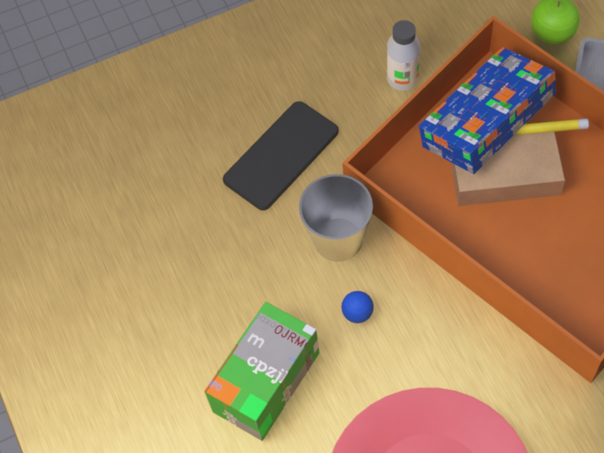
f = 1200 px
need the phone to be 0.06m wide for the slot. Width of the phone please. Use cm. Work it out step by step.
Depth ≈ 157.6 cm
Endpoints: (261, 136), (301, 174)
Size in the image = √((301 - 261)² + (174 - 136)²) = 55 px
True size = depth × size in the image / focal length = 157.6 × 55 / 1200 = 7.2 cm
